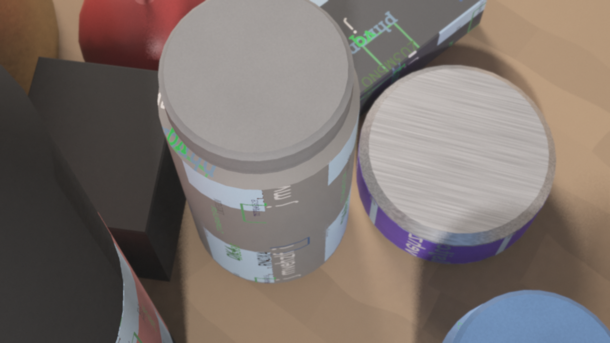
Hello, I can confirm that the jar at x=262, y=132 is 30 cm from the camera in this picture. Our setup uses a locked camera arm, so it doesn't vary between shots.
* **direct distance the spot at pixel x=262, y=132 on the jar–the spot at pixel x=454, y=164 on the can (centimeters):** 13.1
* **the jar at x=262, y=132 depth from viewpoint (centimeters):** 30
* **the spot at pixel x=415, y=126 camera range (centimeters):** 41.4
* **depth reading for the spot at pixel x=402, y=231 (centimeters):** 40.4
